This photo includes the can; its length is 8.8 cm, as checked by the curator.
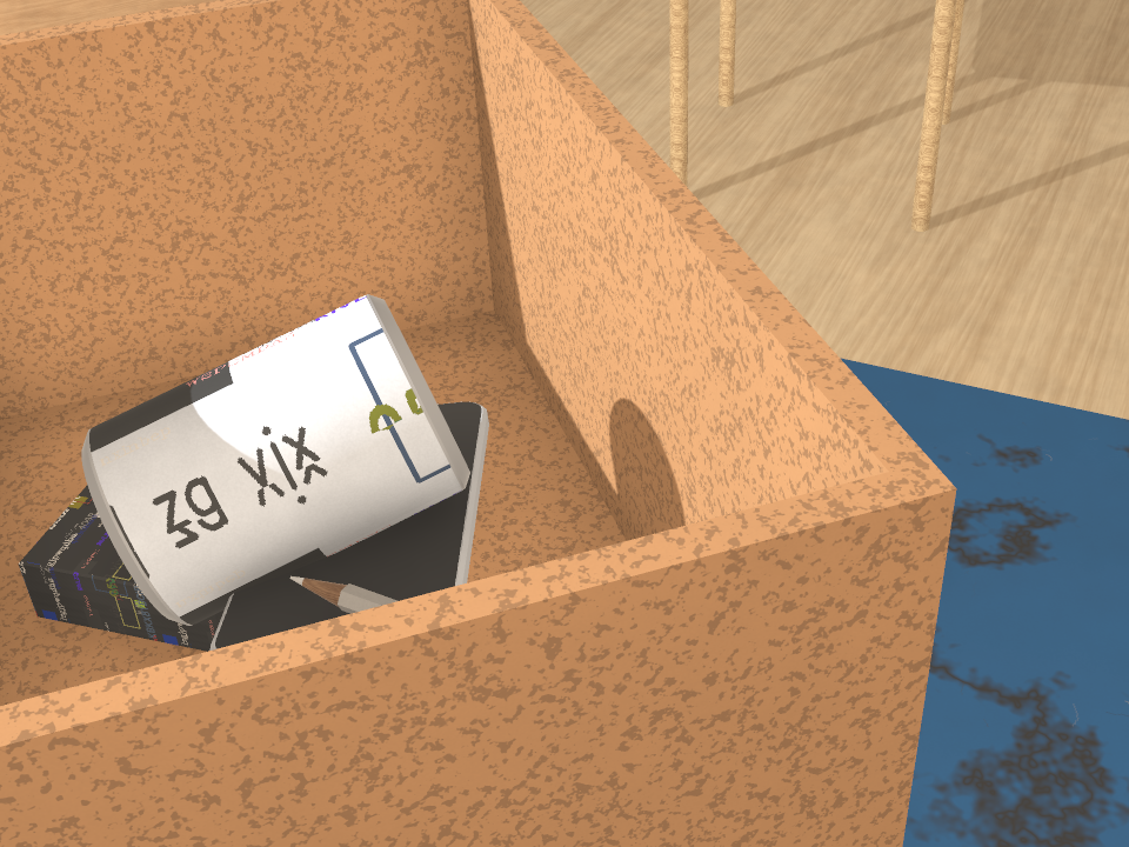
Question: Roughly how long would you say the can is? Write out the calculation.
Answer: True size ≈ 8.8 cm (your figure)
No estimate is needed, so the answer is 8.8 cm.
